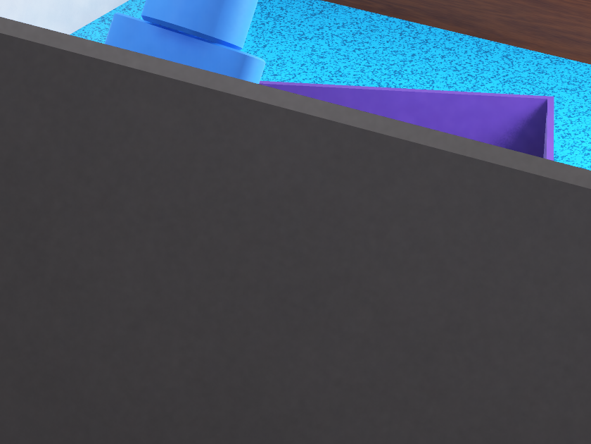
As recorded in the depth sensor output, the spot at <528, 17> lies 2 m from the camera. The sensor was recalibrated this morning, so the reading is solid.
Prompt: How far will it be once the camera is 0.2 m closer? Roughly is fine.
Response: 1.8 m

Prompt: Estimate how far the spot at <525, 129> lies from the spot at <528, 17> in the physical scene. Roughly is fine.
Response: ~0.2 m

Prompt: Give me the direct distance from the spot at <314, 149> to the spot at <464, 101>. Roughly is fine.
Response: ~0.8 m

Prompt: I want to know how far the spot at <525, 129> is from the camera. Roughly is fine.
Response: ~1.8 m

